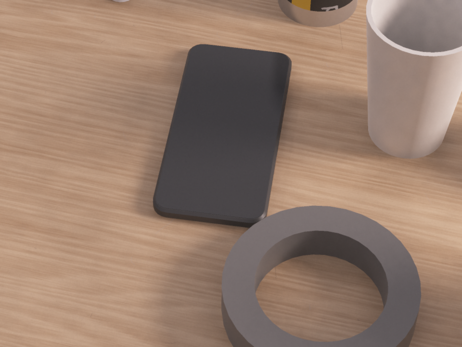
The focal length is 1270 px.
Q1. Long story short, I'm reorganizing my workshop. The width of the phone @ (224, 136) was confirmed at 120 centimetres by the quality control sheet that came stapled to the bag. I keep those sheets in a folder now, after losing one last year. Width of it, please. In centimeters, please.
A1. 120 centimetres can't be right. It looks like about 7 centimetres.

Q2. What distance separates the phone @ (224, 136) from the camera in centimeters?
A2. Approximately 81 centimetres.

